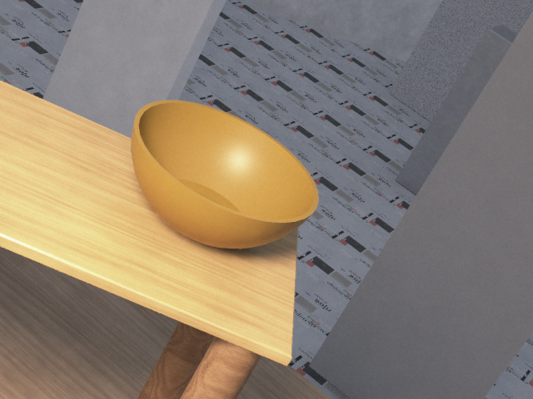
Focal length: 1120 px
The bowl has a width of 11.1 cm.
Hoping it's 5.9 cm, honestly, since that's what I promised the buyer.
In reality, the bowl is 11.1 cm wide.
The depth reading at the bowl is 71.9 cm.
